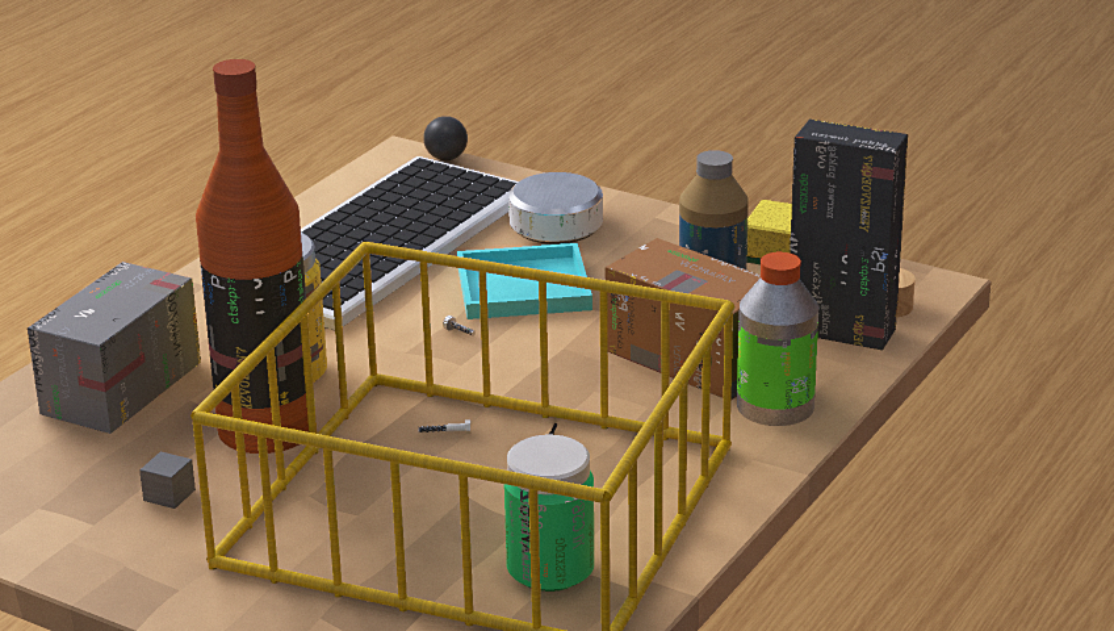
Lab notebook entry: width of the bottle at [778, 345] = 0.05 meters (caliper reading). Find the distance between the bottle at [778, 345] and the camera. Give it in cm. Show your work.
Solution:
Physical span = 5.0 cm (as stated)
Opposite edges: (738, 338), (815, 340)
Span in the image = √((815 - 738)² + (340 - 338)²) = 77 px
Focal length ≈ 2260 px
Distance from the camera = focal length × physical span / span in the image = 2260 × 5.0 / 77 = 146.8 cm
